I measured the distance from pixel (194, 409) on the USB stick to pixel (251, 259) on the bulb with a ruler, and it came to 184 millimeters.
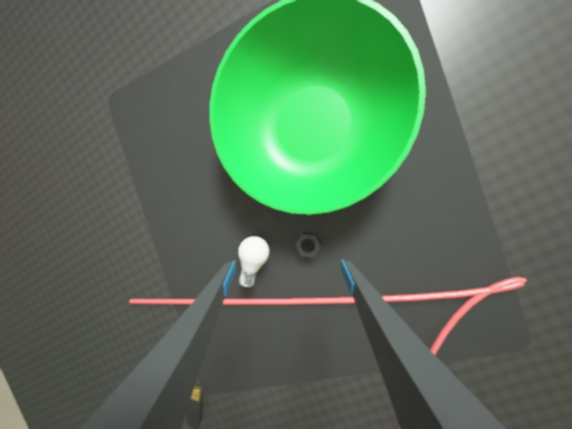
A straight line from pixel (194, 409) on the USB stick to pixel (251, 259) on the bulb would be 184 millimeters long.
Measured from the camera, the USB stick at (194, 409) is 239 millimeters away.
